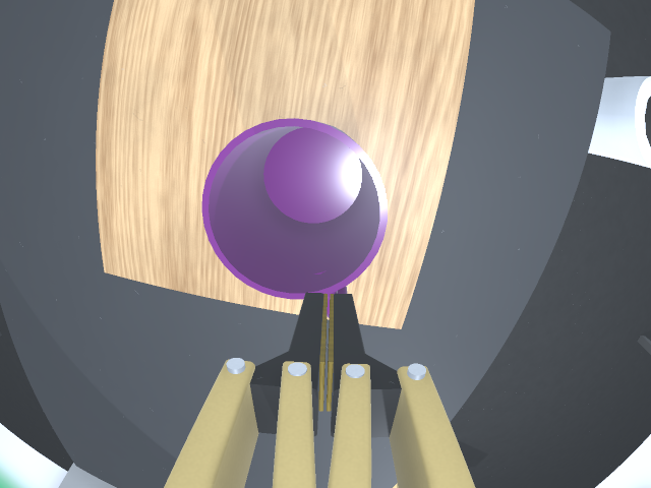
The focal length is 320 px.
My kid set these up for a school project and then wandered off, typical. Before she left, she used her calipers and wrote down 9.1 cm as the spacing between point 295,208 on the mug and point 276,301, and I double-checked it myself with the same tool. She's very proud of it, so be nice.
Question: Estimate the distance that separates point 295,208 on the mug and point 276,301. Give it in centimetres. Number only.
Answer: 9.1

